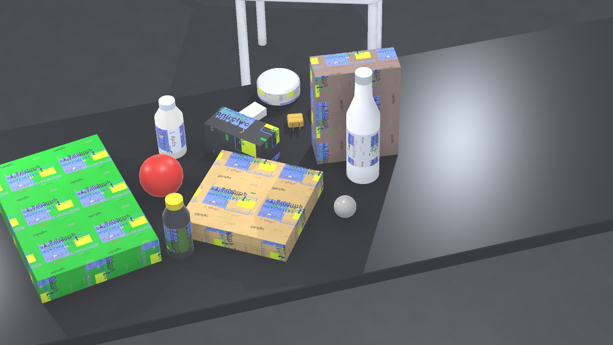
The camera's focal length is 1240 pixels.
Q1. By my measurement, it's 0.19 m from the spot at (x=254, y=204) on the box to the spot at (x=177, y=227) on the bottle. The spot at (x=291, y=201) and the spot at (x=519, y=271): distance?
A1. 1.59 m

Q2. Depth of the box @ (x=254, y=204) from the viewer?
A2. 2.65 m

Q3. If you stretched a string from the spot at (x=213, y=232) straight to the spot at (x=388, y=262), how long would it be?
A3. 0.37 m

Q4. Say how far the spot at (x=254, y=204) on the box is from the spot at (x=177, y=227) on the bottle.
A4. 0.19 m

